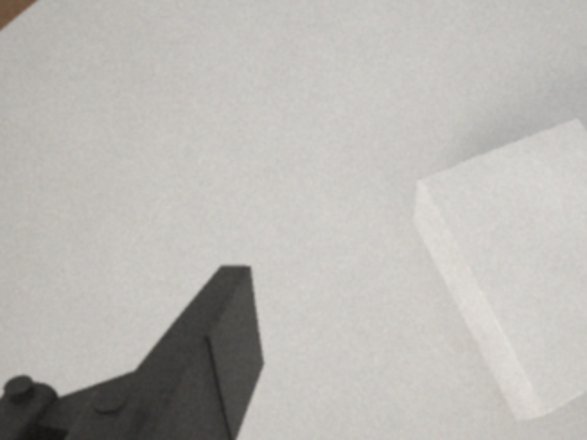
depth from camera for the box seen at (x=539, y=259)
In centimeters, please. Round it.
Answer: 17
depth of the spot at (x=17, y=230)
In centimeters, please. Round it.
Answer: 27
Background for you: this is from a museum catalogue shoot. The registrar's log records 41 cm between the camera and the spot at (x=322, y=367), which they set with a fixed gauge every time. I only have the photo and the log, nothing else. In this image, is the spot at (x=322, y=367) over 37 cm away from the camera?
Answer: yes
